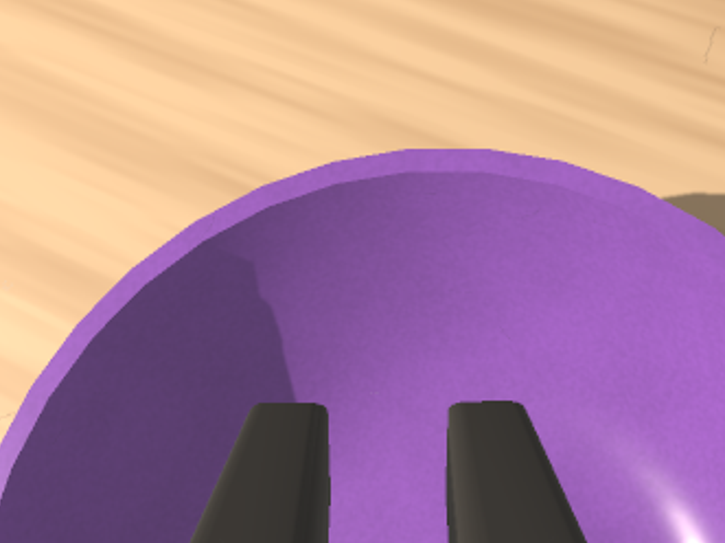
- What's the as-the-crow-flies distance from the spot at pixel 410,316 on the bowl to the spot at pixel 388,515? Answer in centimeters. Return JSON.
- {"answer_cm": 2.6}
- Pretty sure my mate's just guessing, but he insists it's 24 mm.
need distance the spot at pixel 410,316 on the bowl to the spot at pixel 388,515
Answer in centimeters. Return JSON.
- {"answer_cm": 2.6}
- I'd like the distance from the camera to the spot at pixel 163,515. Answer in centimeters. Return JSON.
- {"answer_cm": 15.6}
